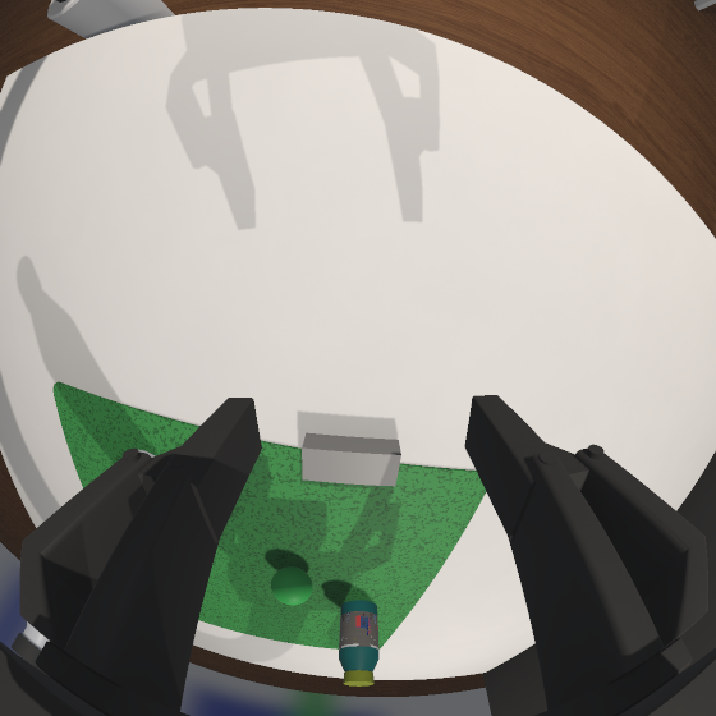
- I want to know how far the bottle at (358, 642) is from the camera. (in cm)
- 22.7 cm
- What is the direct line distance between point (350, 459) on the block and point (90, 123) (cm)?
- 31.5 cm
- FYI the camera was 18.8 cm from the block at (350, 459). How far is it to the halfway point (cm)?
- 9.4 cm
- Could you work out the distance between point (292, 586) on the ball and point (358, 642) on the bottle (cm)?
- 10.4 cm
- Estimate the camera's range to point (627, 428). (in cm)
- 20.7 cm
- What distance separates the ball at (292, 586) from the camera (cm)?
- 22.5 cm
